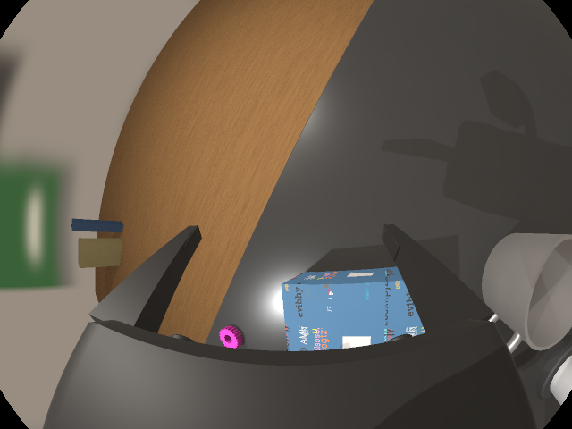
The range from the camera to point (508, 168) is 121 mm.
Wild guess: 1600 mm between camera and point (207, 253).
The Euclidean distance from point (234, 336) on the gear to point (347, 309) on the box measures 177 mm.
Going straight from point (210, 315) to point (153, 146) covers 2009 mm.
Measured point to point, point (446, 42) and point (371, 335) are 341 mm apart.
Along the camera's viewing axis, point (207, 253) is 1499 mm out.
